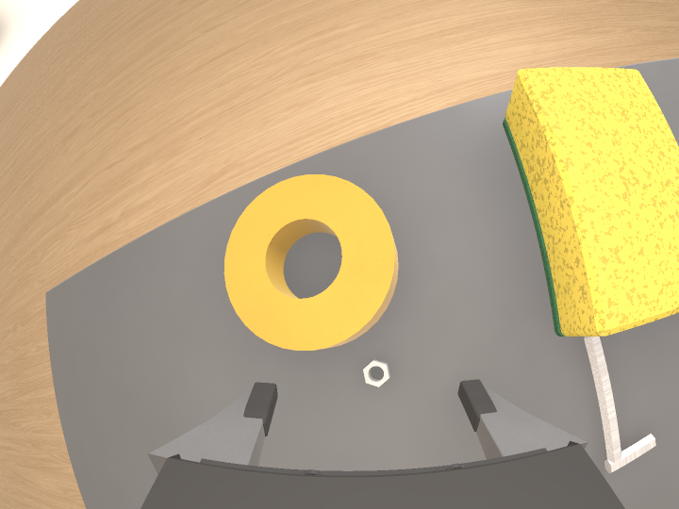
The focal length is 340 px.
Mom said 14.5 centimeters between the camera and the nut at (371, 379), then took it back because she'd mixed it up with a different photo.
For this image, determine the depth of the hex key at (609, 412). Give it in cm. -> 9.7 centimeters.
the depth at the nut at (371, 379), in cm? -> 12.8 centimeters.
